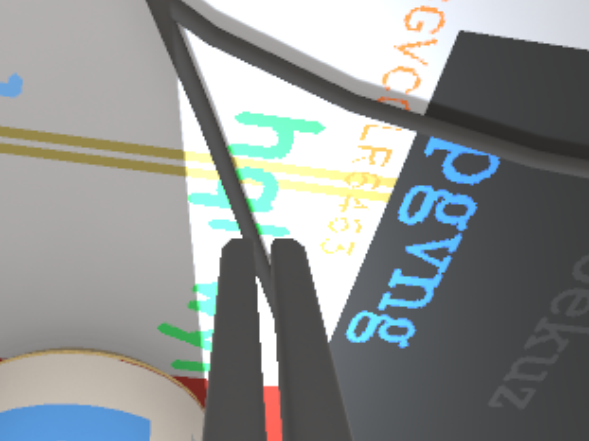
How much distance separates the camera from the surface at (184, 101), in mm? The camera is 175 mm from the surface at (184, 101).
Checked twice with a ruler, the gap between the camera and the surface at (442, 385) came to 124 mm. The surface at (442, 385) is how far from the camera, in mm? It's 124 mm away.
